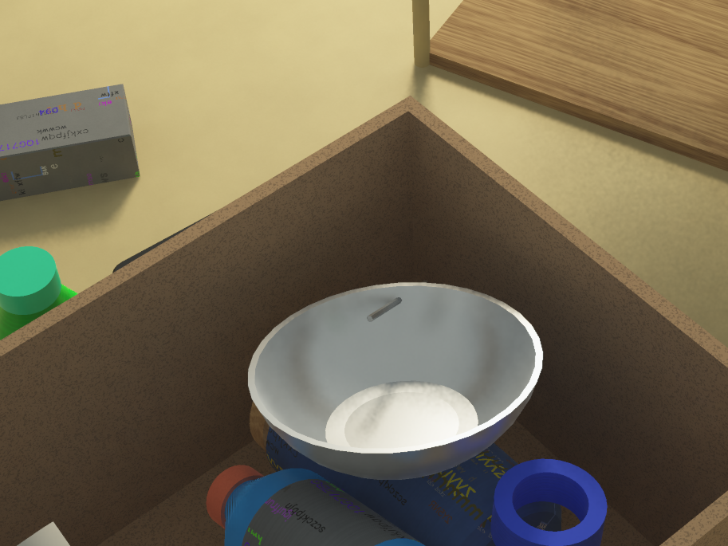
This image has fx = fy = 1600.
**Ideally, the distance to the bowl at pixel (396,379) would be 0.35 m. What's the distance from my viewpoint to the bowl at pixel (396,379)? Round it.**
approx. 0.74 m

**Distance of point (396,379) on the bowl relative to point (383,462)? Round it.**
approx. 0.1 m

